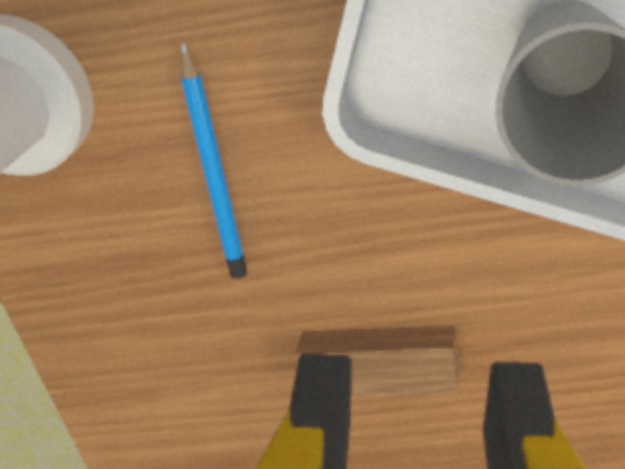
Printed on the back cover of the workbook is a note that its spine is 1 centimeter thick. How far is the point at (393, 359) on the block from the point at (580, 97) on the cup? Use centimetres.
19.9
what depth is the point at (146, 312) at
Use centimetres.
56.6
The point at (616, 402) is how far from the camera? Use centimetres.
53.3
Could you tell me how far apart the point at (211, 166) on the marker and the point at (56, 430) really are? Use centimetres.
143.7
